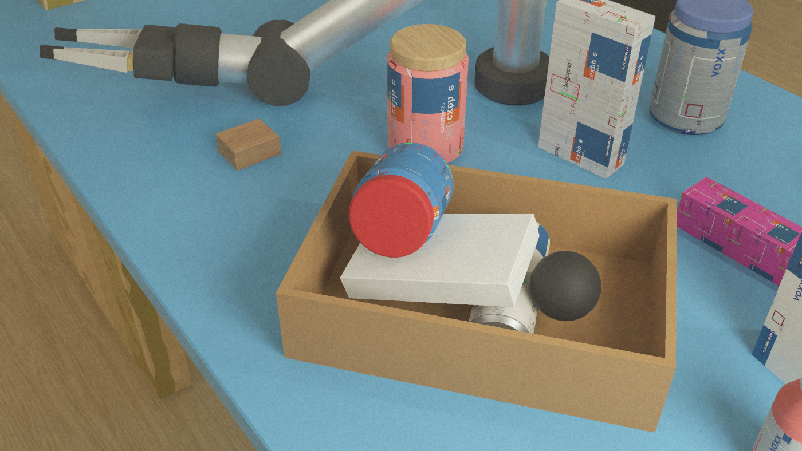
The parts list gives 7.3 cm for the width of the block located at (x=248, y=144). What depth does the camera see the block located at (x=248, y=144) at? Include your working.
Actual span = 7.3 cm (your figure)
Edge pixels: (221, 154), (276, 134)
Span in the image = √((276 - 221)² + (154 - 134)²) = 59 px
Focal length ≈ 830 px
Distance from the camera = focal length · actual span / span in the image = 830 · 7.3 / 59 = 102.7 cm
